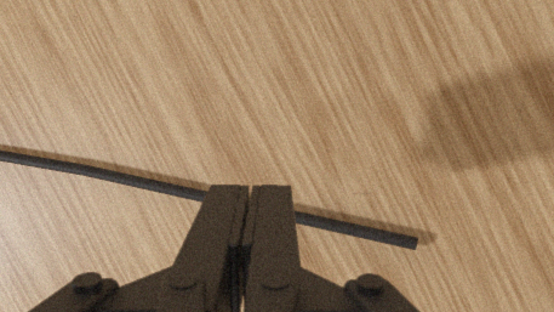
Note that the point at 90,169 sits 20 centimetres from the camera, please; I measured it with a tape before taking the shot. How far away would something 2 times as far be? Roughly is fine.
40 centimetres
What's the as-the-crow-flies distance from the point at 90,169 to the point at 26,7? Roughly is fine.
Approx. 5 centimetres
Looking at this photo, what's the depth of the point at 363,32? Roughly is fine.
Approx. 16 centimetres
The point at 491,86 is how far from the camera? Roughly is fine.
Approx. 16 centimetres
